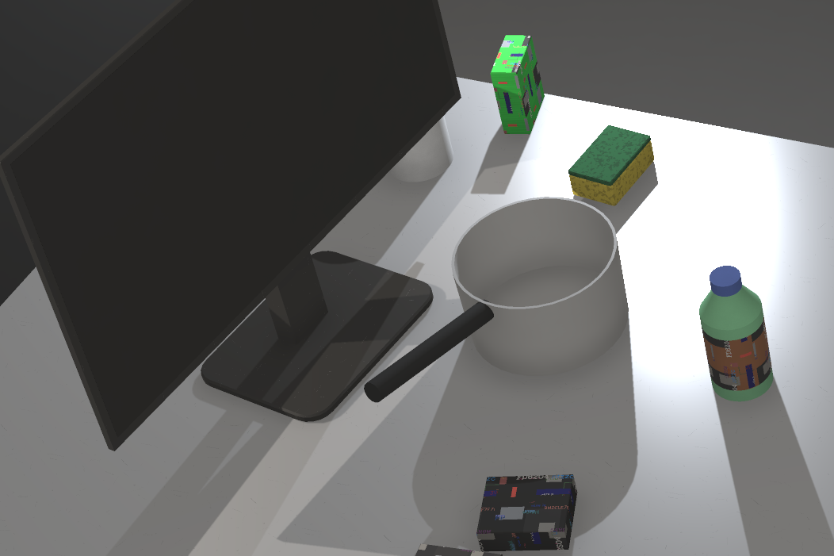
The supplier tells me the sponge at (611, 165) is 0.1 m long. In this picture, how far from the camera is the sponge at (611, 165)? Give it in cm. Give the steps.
Real size ≈ 10.0 cm (given)
Opposite edges: (584, 196), (638, 133)
Size in the image = √((638 − 584)² + (196 − 133)²) = 83 px
Focal length ≈ 2590 px
Distance = focal length × real size / size in the image = 2590 × 10.0 / 83 = 312.0 cm
